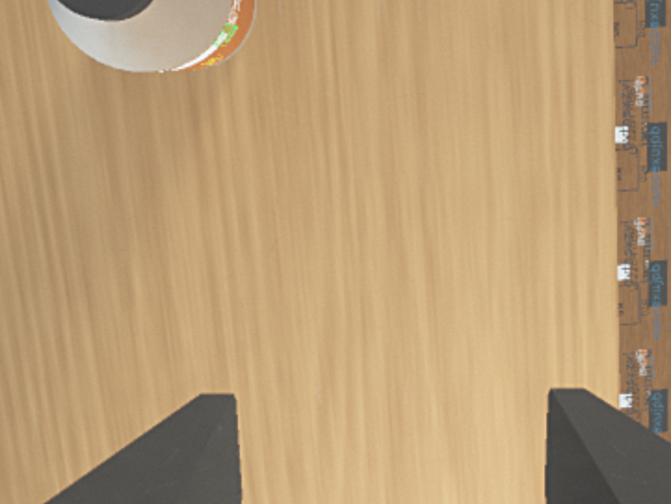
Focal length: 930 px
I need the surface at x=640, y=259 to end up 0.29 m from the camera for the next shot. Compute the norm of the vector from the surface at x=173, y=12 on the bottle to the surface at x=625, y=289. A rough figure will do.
About 1.23 m.
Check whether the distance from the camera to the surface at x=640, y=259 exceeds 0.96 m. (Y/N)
Y.
